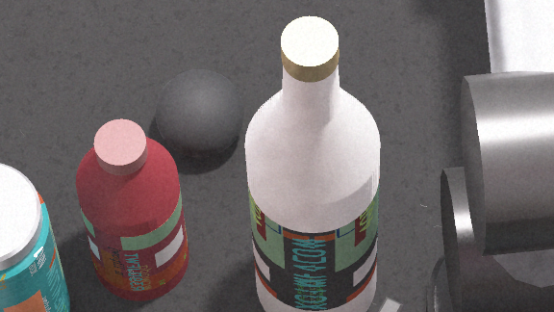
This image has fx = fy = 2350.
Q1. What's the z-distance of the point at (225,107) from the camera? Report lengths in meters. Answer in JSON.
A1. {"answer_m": 1.487}

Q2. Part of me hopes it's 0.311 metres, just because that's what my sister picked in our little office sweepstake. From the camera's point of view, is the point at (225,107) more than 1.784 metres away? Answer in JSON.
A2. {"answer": false}

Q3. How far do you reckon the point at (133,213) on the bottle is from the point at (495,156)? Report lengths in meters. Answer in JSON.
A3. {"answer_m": 0.302}

